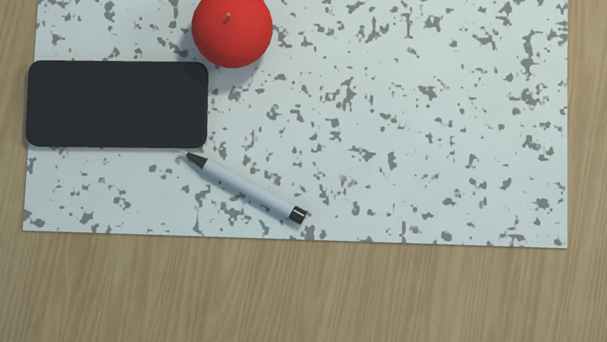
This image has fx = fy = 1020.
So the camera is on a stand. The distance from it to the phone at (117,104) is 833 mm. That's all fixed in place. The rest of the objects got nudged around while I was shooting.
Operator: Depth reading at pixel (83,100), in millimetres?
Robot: 833 mm
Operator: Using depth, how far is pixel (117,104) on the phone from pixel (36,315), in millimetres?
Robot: 181 mm
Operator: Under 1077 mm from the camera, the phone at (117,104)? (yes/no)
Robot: Yes
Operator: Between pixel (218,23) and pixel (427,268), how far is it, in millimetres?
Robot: 257 mm
